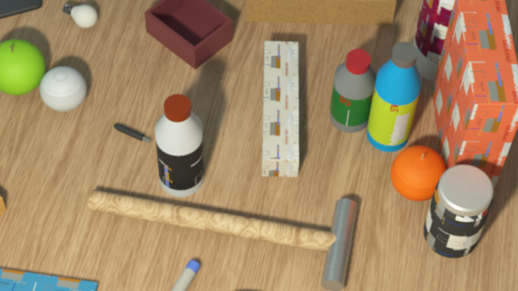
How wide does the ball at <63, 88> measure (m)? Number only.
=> 0.05
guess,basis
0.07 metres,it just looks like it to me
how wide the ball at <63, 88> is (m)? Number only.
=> 0.05
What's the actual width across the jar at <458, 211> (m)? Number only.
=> 0.07
